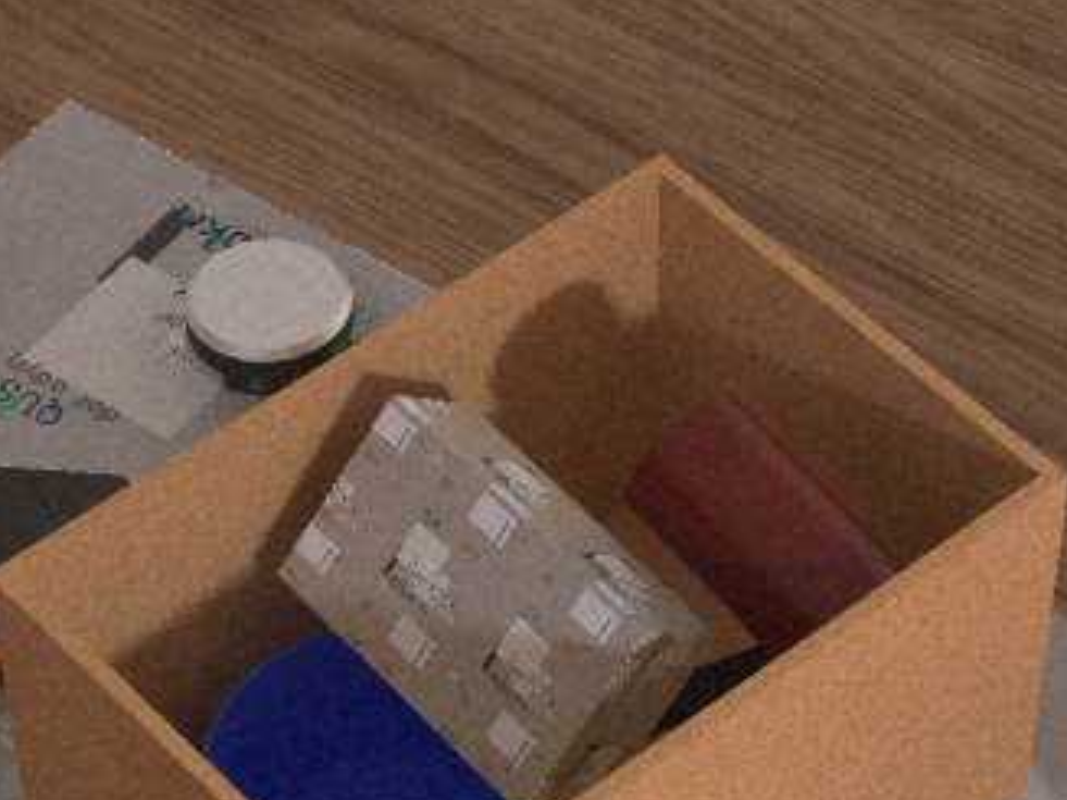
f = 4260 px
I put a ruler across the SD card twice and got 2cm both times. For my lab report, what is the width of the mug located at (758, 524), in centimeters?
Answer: Roughly 7cm.
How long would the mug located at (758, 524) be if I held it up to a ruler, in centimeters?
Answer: My estimate is 11cm.
